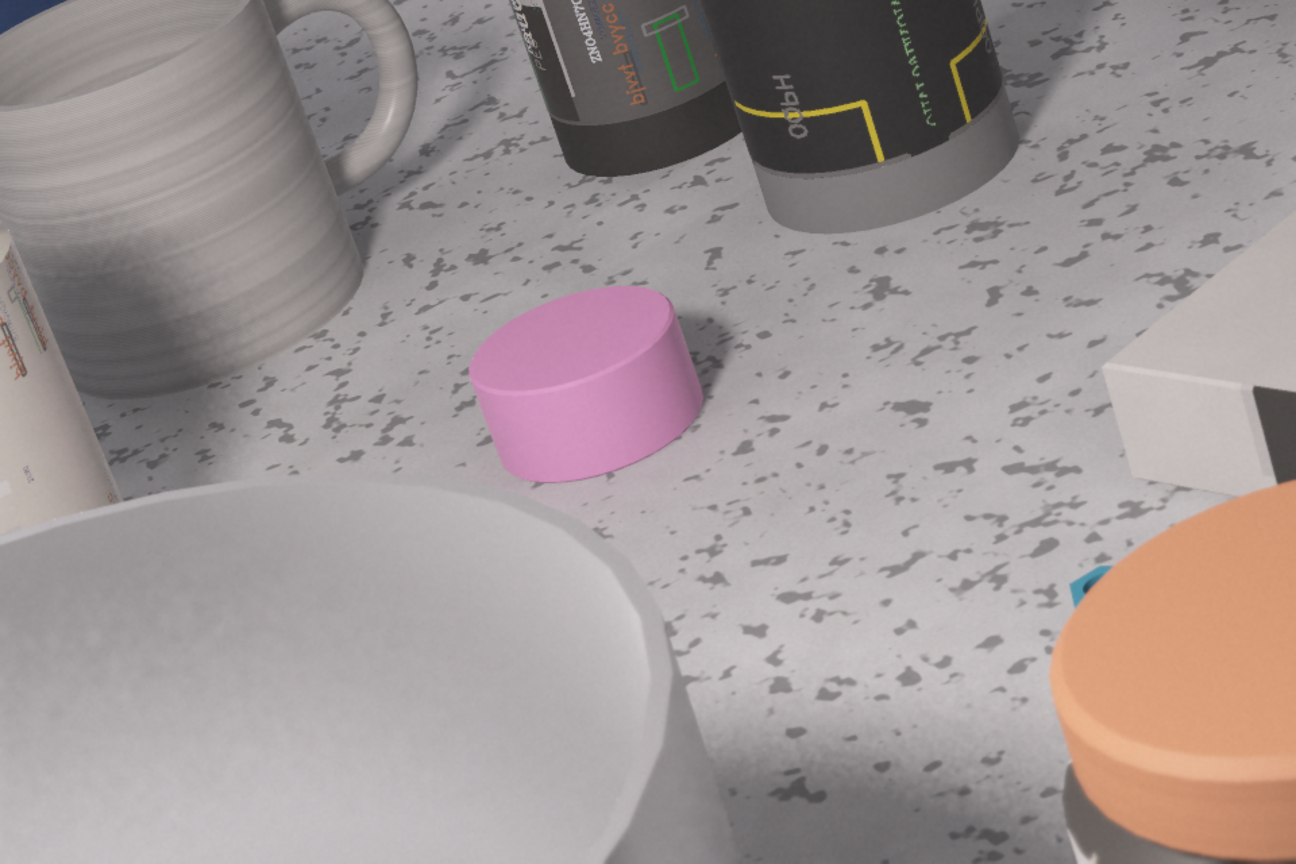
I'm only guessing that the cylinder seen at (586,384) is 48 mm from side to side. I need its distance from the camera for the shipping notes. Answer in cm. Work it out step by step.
True span ≈ 4.6 cm
Opposite edges: (486, 421), (686, 348)
Span in the image = √((686 - 486)² + (421 - 348)²) = 213 px
Focal length ≈ 3680 px
Depth = focal length · true span / span in the image = 3680 · 4.6 / 213 = 79.5 cm
